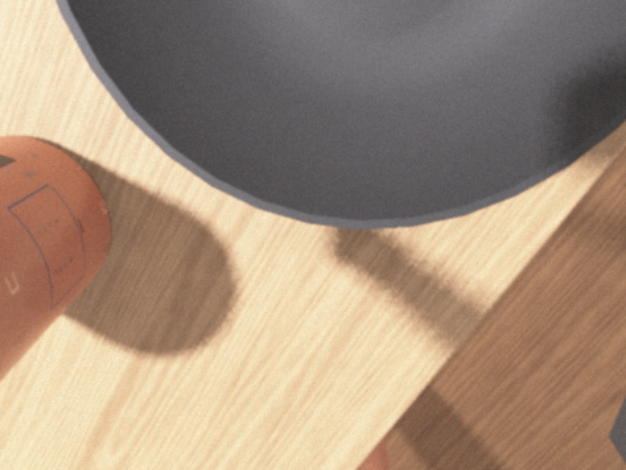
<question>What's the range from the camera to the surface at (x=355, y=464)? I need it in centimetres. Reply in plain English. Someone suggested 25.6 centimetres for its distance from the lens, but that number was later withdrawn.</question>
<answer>The surface at (x=355, y=464) is at a depth of 25.8cm.</answer>
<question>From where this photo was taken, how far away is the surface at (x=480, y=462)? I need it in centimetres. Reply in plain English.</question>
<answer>The camera is separated from the surface at (x=480, y=462) by 116.8cm.</answer>
